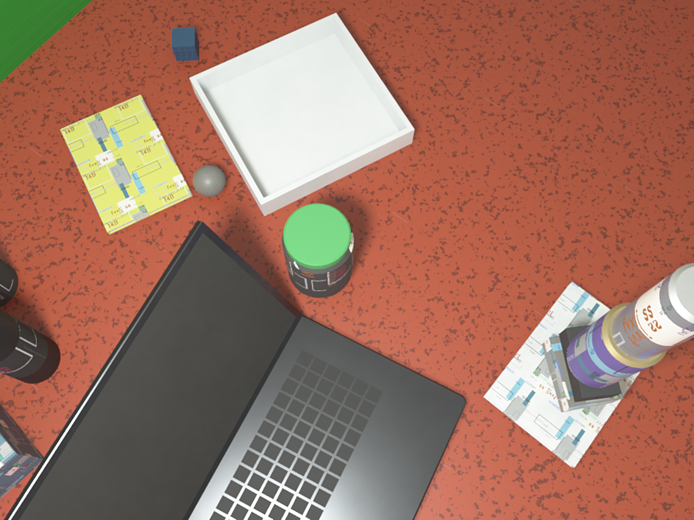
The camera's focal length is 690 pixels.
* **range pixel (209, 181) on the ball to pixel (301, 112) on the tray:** 175mm
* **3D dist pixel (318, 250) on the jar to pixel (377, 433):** 230mm
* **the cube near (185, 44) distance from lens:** 984mm
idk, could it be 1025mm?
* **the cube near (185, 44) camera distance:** 984mm
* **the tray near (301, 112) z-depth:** 981mm
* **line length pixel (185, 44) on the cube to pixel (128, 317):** 396mm
